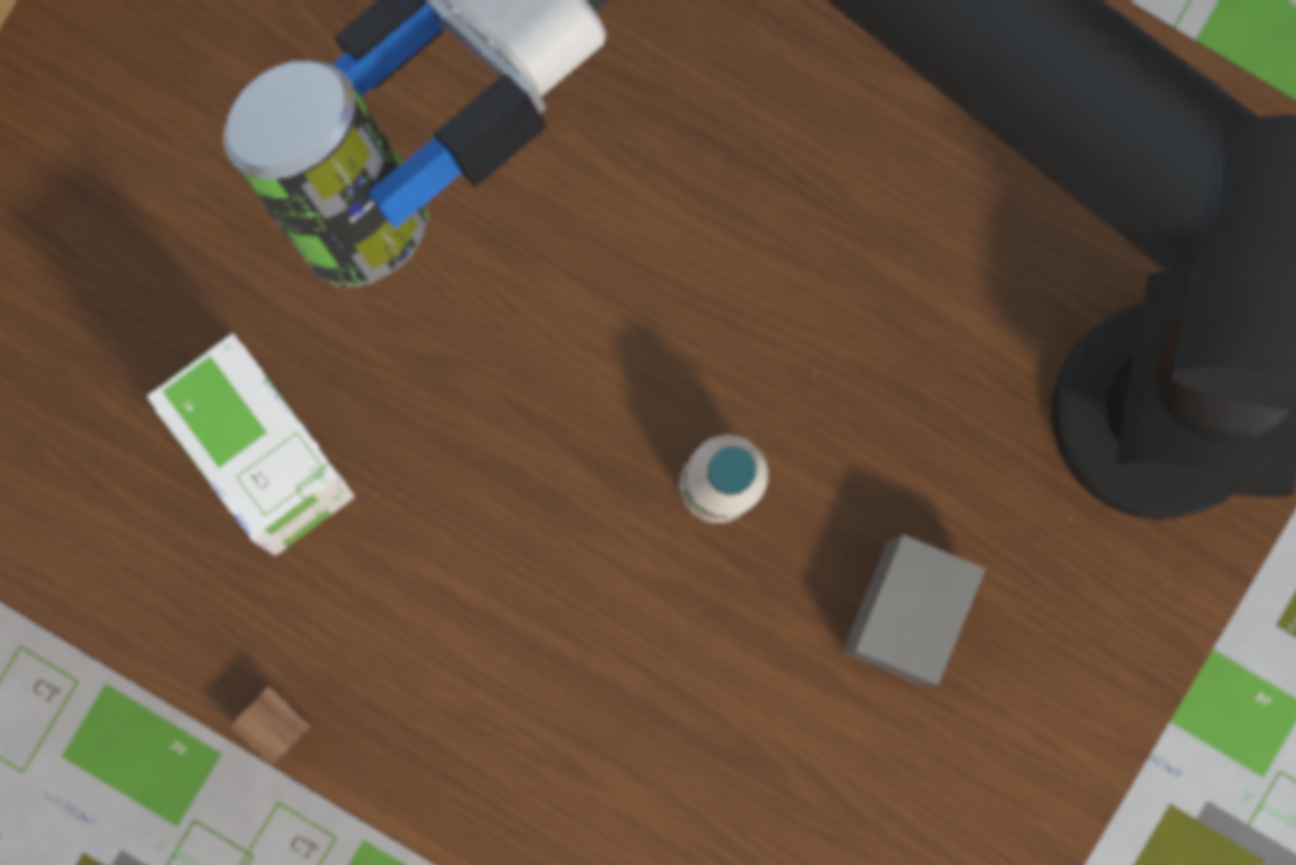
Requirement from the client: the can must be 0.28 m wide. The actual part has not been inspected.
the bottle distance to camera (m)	1.66
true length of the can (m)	0.12
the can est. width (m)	0.07
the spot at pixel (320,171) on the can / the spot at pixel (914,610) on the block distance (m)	0.54
